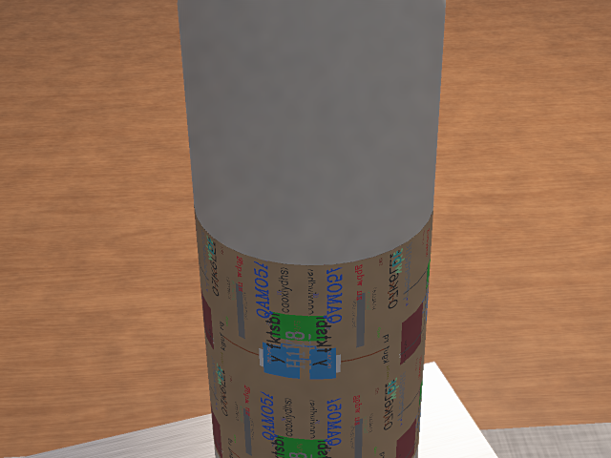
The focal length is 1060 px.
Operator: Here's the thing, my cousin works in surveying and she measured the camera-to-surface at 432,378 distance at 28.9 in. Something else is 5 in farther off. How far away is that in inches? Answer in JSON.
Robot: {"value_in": 33.9}
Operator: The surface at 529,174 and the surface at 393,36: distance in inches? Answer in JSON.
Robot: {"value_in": 112.4}
